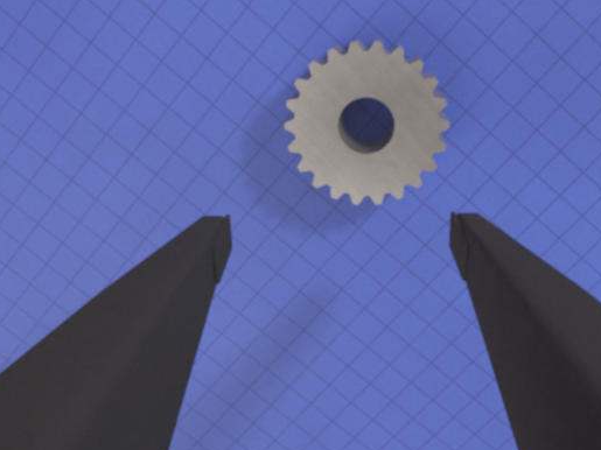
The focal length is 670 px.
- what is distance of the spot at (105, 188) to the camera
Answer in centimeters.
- 19.6 cm
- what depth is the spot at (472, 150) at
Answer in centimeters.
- 17.9 cm
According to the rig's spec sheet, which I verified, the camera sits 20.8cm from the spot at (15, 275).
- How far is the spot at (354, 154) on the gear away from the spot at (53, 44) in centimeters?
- 8.7 cm
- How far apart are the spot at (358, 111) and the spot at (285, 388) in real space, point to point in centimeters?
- 8.8 cm
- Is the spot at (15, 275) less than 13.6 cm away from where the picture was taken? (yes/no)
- no
